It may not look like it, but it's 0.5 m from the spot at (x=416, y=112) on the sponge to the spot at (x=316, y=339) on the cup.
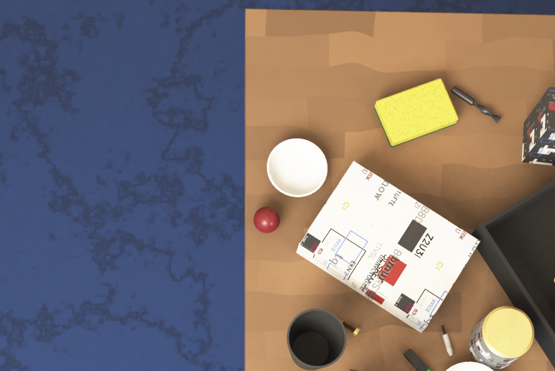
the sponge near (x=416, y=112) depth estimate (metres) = 3.2
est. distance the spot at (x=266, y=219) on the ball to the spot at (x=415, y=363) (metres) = 0.4
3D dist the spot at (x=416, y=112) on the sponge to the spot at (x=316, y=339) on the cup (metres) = 0.5
